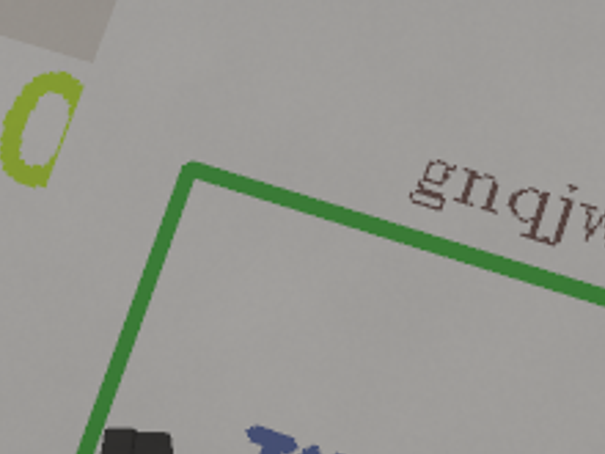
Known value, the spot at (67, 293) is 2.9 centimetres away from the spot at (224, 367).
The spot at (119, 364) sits 23.5 centimetres from the camera.
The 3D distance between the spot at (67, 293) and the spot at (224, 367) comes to 2.9 centimetres.
